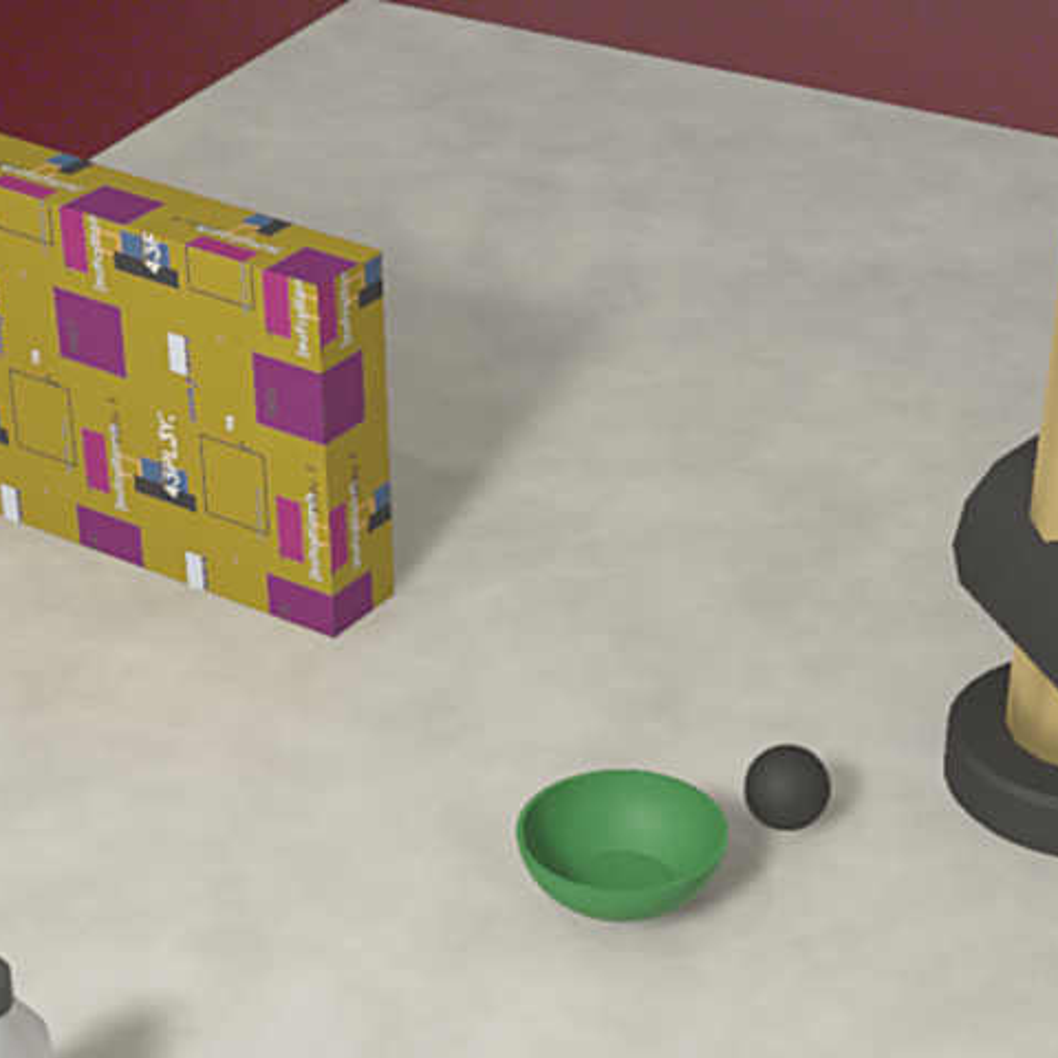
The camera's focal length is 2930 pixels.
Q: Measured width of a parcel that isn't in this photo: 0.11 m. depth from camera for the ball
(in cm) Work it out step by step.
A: True span ≈ 4.1 cm
Opposite edges: (756, 818), (817, 757)
Span in pixels = sqrt((817 - 756)^2 + (818 - 757)^2) = 86 px
Depth = focal length * true span / span in pixels = 2930 * 4.1 / 86 = 139.7 cm
